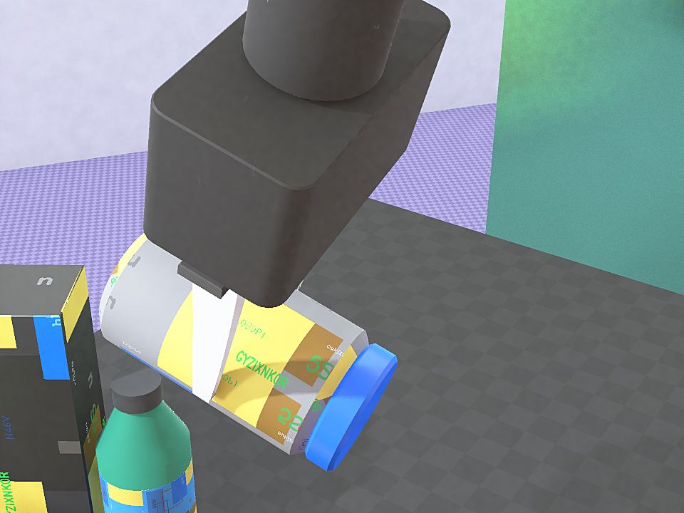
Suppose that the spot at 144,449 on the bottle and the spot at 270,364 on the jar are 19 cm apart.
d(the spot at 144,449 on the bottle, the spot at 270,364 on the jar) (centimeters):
19
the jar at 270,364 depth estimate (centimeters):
41
